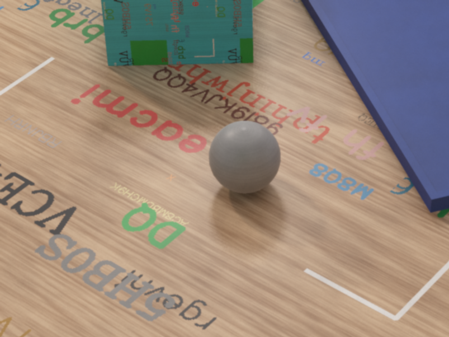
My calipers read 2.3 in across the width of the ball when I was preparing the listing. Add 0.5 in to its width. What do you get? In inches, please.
2.8 in

